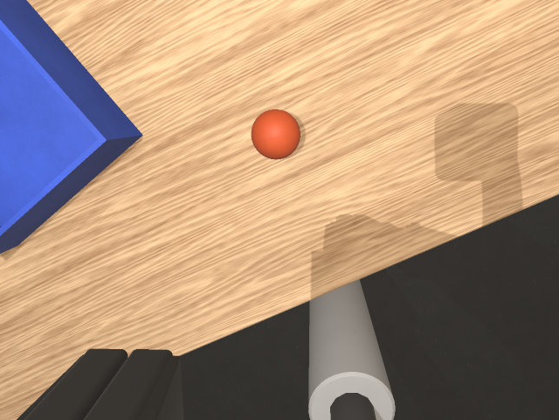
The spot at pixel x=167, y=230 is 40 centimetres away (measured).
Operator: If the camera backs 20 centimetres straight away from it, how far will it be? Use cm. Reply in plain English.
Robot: That would be 60 centimetres.
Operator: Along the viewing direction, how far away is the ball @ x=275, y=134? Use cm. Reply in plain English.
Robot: The depth is 33 centimetres.
